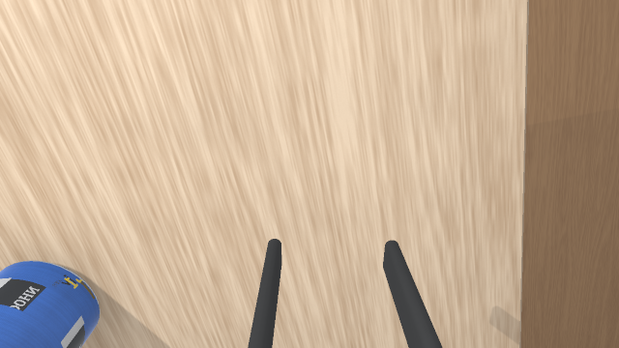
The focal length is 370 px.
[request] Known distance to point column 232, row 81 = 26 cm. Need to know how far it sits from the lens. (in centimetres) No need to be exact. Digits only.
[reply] 26
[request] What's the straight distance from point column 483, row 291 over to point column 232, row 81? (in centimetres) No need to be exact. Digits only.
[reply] 28
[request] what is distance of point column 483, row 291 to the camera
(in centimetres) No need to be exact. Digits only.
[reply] 33
